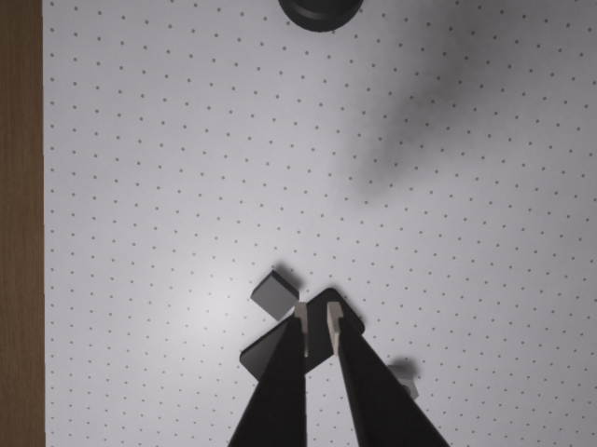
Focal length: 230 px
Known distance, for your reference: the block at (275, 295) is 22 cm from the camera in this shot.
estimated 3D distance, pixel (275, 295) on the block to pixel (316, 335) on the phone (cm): 6.6
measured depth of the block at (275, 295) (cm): 22
